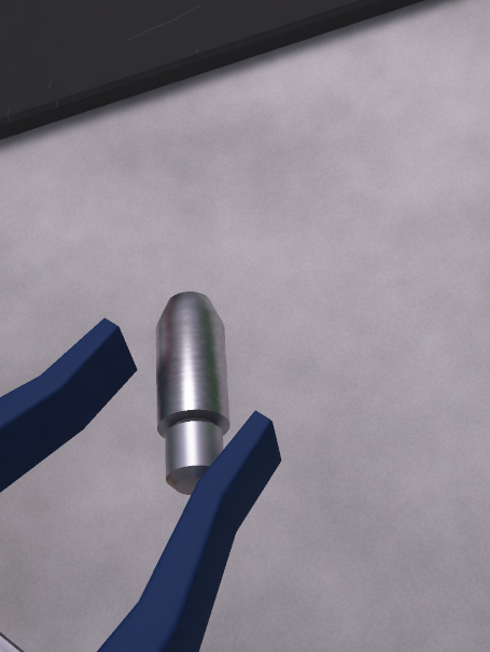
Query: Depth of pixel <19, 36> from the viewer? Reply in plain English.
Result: About 431 mm.
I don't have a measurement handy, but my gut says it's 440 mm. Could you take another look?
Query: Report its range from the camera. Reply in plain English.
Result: Its depth is about 431 mm.
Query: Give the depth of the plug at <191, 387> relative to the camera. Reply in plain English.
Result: I'd say 222 mm.
